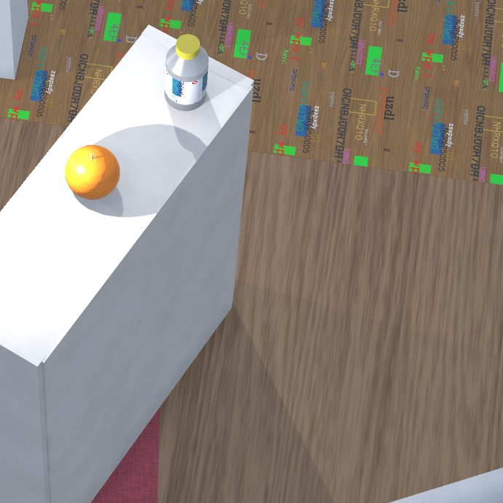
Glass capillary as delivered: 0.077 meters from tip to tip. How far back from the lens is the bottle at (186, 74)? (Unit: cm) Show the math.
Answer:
Real span ≈ 5.3 cm
Opposite edges: (165, 71), (207, 73)
Span in the image = √((207 - 165)² + (73 - 71)²) = 42 px
Focal length ≈ 2280 px
Distance from the camera = focal length · real span / span in the image = 2280 · 5.3 / 42 = 287.7 cm
